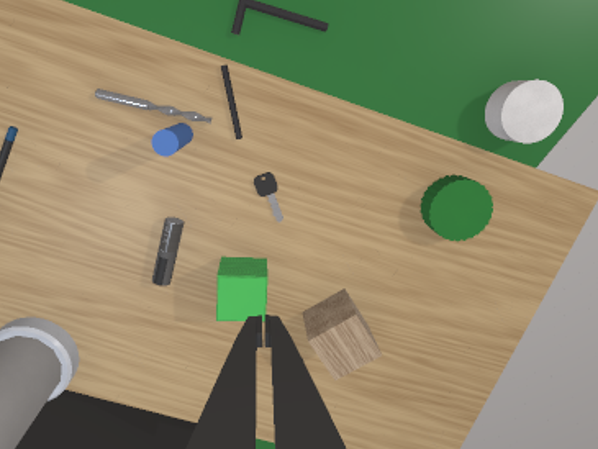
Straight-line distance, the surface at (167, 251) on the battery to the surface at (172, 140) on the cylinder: 123 millimetres.
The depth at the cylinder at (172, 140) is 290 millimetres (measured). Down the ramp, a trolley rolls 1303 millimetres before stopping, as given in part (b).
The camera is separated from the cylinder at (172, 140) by 290 millimetres.
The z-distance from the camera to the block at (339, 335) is 378 millimetres.
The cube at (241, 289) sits 361 millimetres from the camera.
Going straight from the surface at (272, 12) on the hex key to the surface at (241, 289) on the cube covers 240 millimetres.
